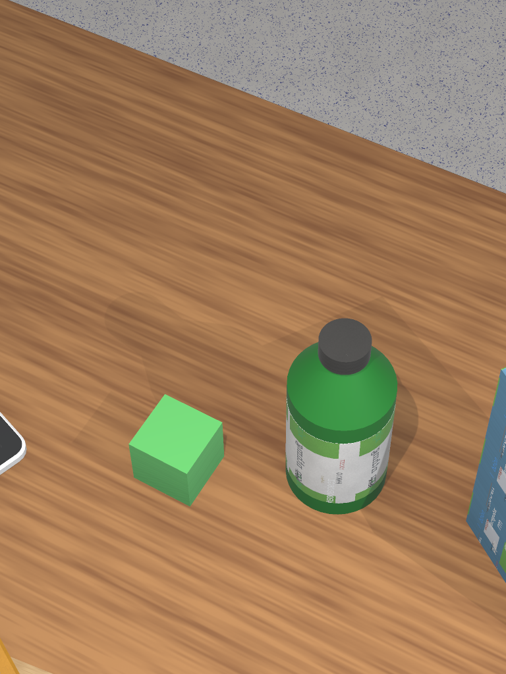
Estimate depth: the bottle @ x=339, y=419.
The depth is 84.7 cm.
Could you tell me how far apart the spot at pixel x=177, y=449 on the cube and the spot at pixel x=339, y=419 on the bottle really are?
I get 11.9 cm.
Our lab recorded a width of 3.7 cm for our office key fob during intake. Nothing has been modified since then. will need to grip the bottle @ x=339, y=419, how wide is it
It measures about 6.3 cm.
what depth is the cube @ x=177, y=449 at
Estimated at 91.4 cm.
